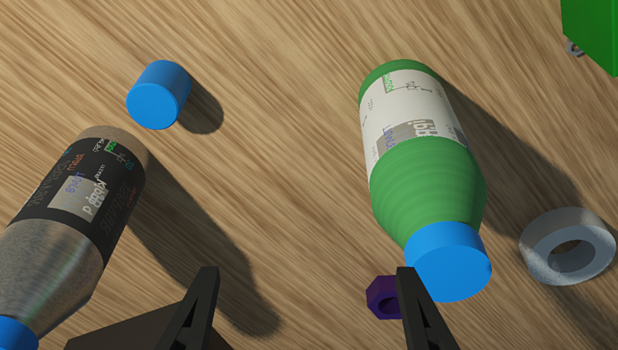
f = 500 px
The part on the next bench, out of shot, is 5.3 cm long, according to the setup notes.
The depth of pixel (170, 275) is 39 cm.
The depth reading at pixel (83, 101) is 31 cm.
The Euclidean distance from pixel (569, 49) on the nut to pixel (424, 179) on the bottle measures 14 cm.
